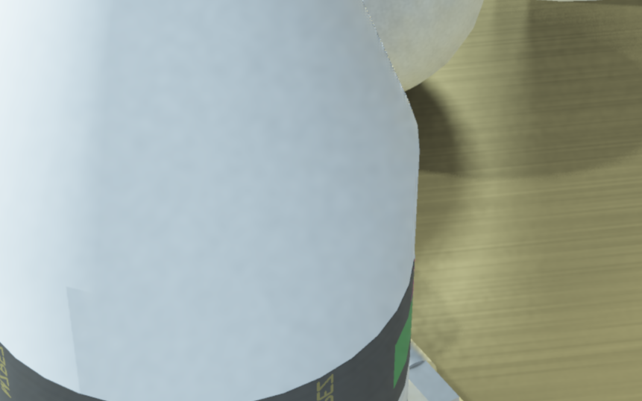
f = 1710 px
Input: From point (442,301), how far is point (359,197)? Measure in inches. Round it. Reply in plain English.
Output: Roughly 6 in.
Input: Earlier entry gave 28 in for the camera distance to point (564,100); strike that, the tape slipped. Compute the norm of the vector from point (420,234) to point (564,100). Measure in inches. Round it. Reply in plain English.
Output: About 2 in.
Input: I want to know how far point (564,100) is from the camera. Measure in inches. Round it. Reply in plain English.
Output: About 14 in from the camera.
